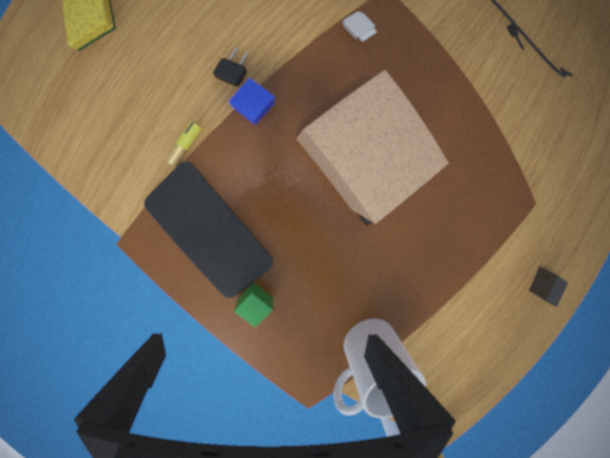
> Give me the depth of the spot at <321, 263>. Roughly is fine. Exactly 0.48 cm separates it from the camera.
It looks closer to 33 cm, so I'd double-check that 0.48 cm.
